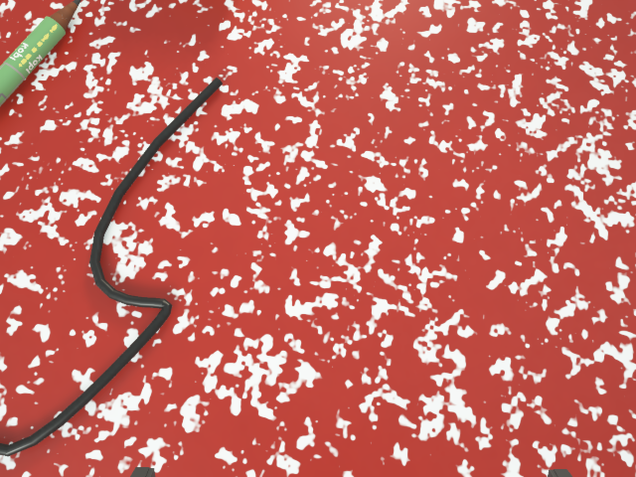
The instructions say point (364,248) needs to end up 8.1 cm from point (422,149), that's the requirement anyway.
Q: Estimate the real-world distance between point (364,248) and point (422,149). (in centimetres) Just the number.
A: 5.6
